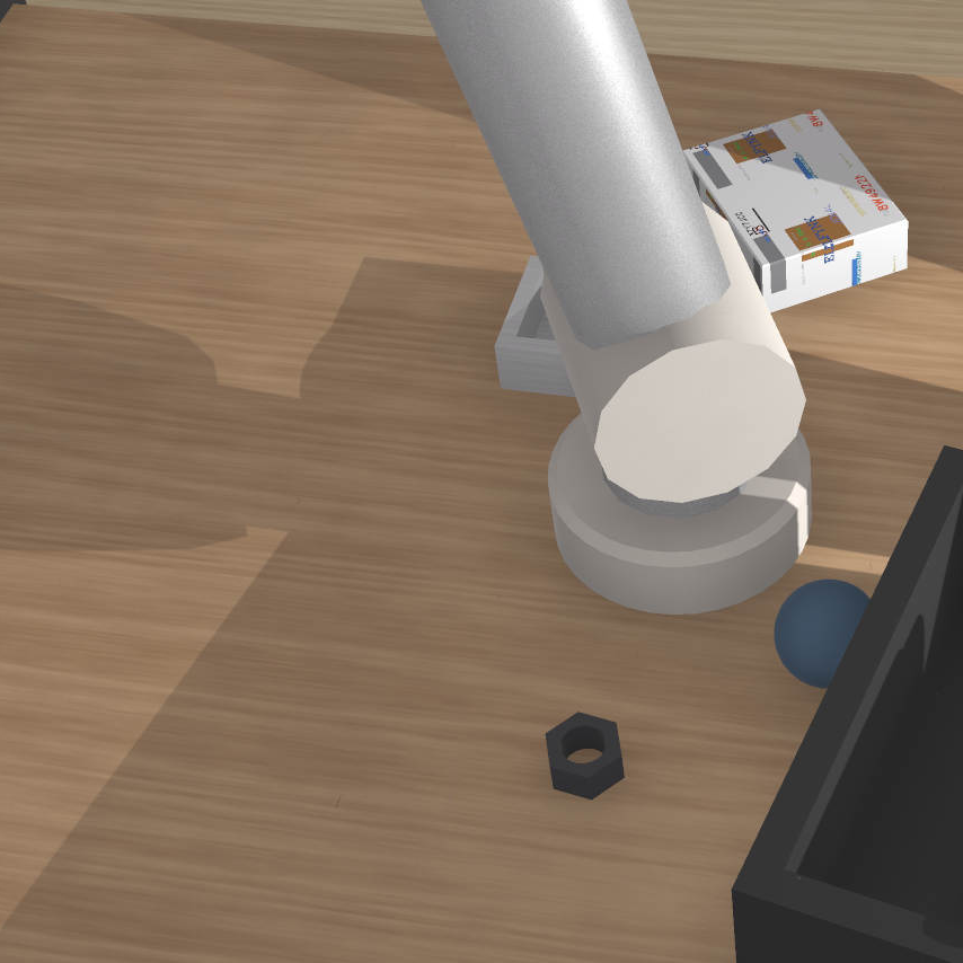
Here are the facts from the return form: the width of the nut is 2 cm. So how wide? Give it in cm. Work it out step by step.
True size ~ 2.0 cm (given)
So the width is 2.0 cm.
